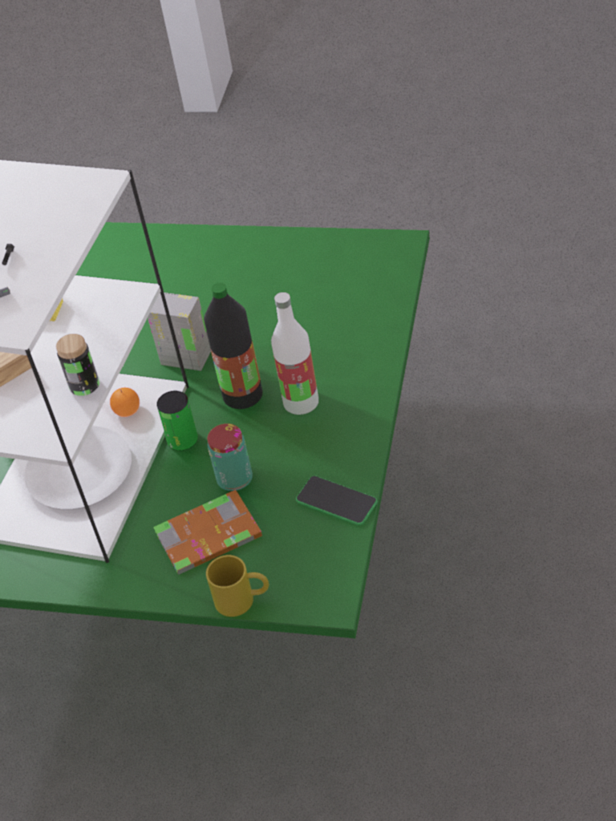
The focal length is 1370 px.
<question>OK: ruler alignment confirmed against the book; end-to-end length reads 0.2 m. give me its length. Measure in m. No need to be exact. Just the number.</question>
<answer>0.2</answer>
